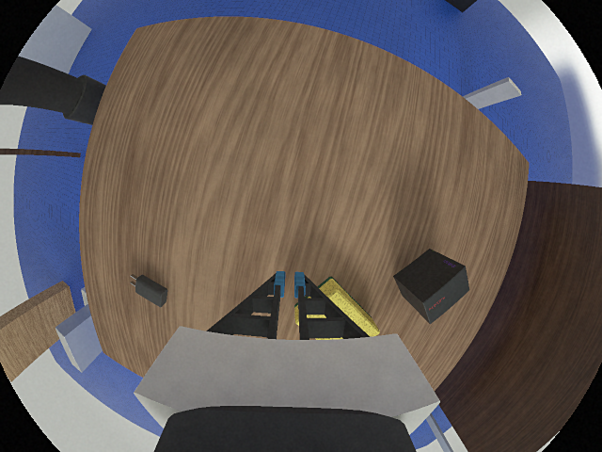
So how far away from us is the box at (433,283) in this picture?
190 mm

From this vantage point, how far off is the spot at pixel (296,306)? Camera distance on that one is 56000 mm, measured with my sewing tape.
It looks closer to 242 mm, so I'd double-check that 56000 mm.

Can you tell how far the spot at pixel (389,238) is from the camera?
242 mm

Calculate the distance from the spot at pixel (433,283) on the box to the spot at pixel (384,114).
208 mm

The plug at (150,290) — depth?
218 mm

